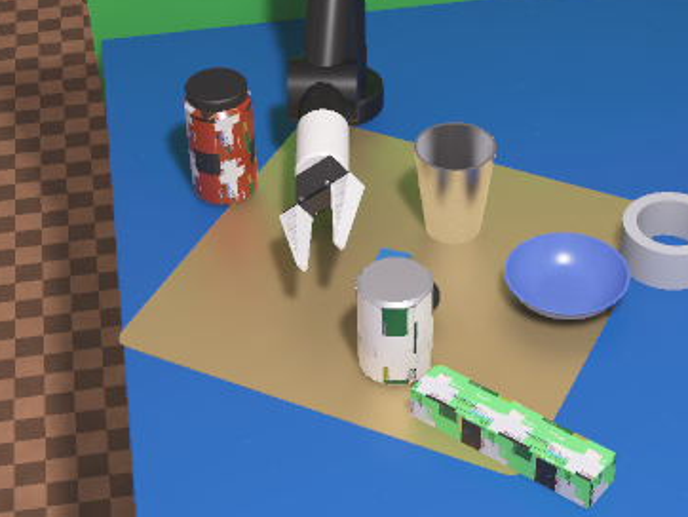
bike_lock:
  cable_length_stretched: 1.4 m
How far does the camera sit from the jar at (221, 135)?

1.7 m

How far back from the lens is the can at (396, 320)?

1.48 m

